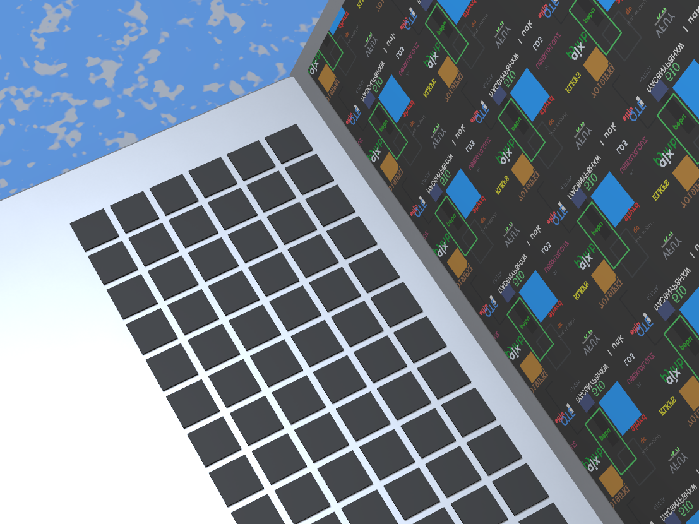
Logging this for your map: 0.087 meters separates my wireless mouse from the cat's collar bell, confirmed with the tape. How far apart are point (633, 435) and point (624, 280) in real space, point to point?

0.058 meters

